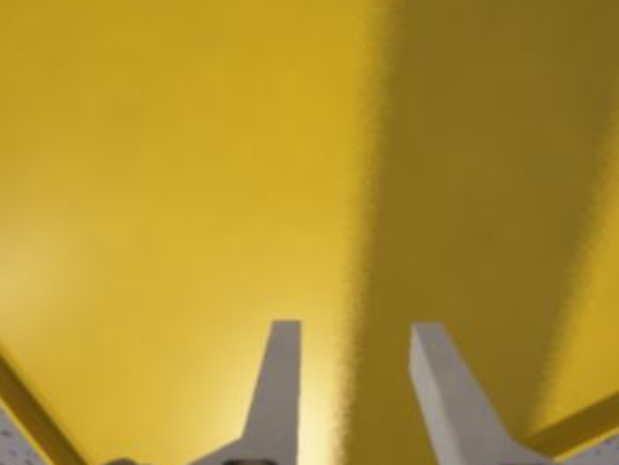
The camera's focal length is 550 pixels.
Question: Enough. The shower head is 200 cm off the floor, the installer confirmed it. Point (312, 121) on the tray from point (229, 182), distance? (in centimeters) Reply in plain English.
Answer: Measured in 3D, the distance from point (312, 121) on the tray to point (229, 182) is 4cm.

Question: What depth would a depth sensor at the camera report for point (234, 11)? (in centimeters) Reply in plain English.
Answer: Point (234, 11) has a depth from the camera of 19.1cm.

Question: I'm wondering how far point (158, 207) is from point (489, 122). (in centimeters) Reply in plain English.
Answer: The 3D distance between point (489, 122) and point (158, 207) comes to 13cm.

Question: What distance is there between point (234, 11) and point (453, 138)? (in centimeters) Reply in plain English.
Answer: Going straight from point (234, 11) to point (453, 138) covers 9.3cm.

